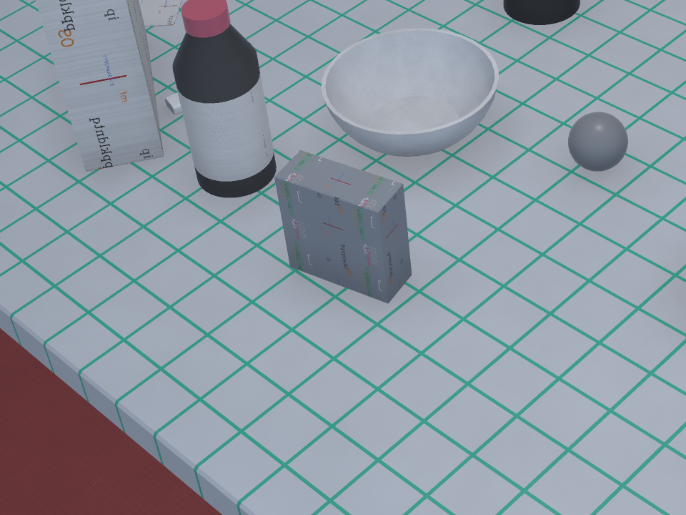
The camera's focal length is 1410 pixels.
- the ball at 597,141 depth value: 931 mm
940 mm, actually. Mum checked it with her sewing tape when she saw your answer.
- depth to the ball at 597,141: 940 mm
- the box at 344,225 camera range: 868 mm
